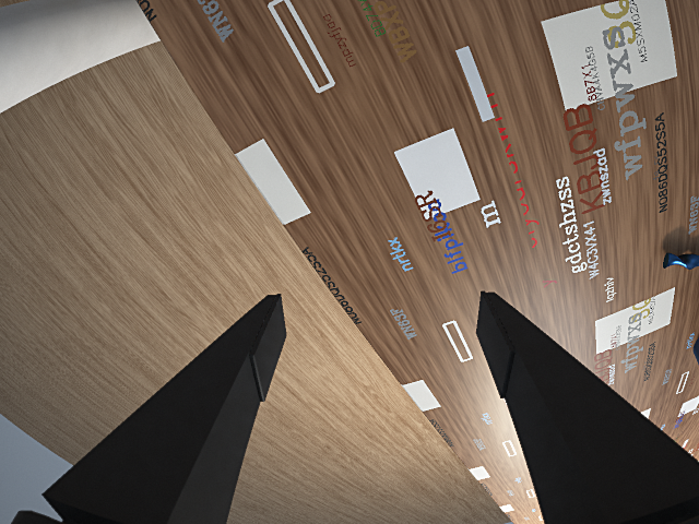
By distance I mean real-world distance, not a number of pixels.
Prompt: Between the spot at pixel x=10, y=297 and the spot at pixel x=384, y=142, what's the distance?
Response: ~225.9 centimetres

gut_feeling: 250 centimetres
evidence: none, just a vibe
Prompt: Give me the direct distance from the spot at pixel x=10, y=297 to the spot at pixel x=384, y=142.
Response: ~225.9 centimetres

